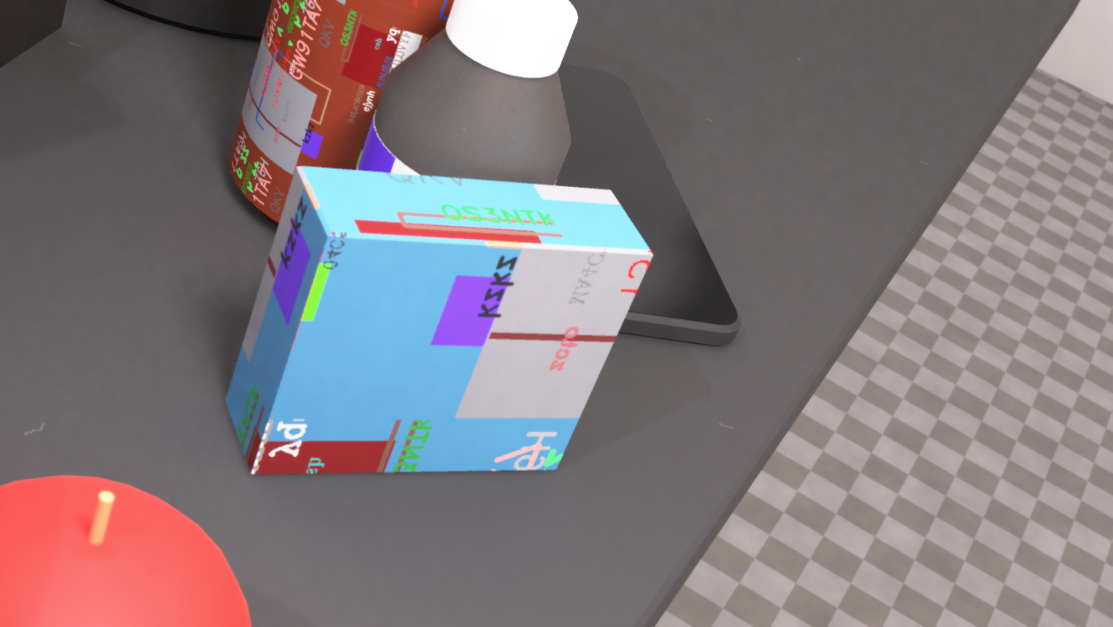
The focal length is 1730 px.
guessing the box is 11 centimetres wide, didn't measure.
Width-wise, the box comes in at 9 centimetres.
